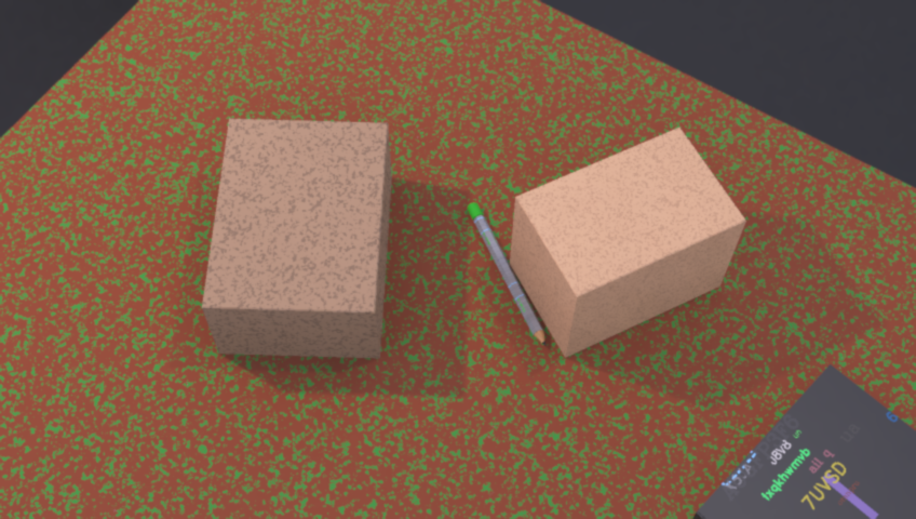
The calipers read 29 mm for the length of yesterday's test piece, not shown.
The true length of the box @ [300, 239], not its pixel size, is 171 mm.
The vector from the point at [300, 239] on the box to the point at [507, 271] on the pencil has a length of 161 mm.
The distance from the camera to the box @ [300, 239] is 870 mm.
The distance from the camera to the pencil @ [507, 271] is 934 mm.
